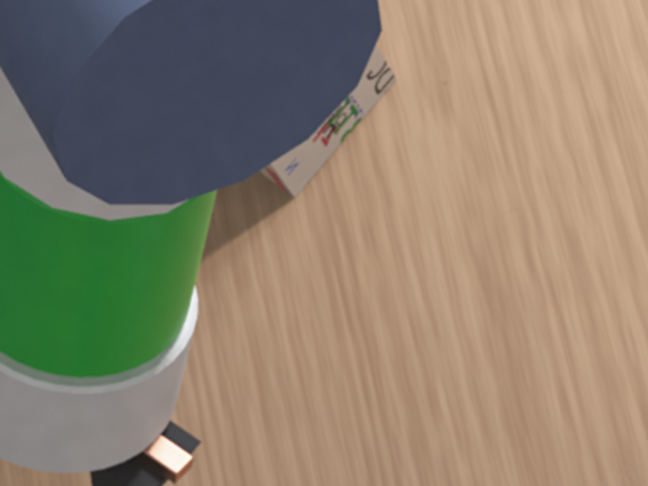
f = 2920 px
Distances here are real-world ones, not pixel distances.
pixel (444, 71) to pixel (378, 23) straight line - 32.1 cm
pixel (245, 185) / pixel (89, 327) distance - 25.3 cm
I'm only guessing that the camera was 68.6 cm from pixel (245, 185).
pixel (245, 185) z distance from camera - 109.9 cm
